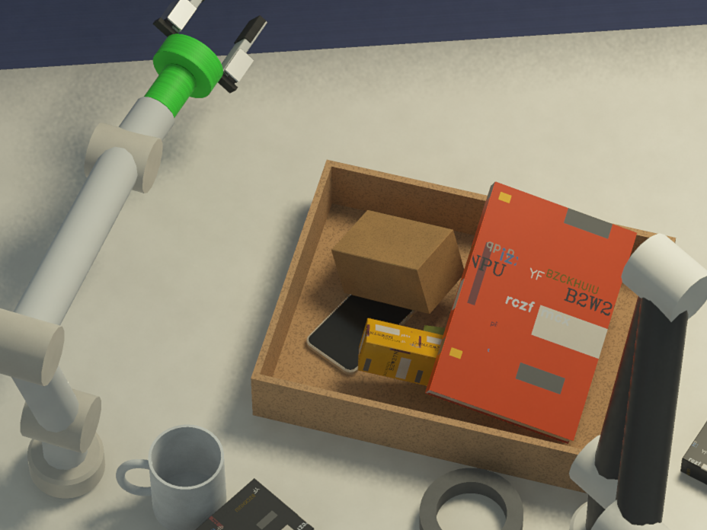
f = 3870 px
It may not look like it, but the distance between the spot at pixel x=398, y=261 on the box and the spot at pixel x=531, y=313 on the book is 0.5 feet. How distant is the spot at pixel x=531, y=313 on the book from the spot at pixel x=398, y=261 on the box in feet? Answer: 0.5 feet, as you mentioned.
